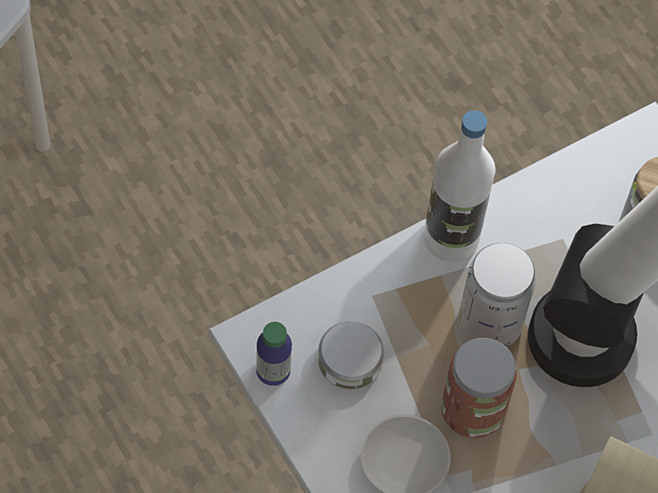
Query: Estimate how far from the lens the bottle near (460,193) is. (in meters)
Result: 2.51 meters
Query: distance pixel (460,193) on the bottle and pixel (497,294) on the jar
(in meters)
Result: 0.14 meters
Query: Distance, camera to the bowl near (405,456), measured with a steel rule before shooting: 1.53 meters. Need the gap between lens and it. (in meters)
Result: 1.53 meters
